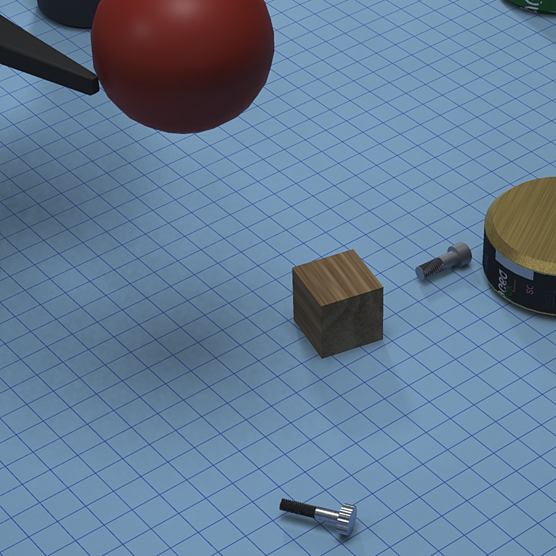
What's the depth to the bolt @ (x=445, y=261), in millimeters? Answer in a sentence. Measured from the camera, the bolt @ (x=445, y=261) is 1006 mm away.
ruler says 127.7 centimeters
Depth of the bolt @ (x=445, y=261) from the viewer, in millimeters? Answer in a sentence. The range from the camera to the bolt @ (x=445, y=261) is 1277 mm.
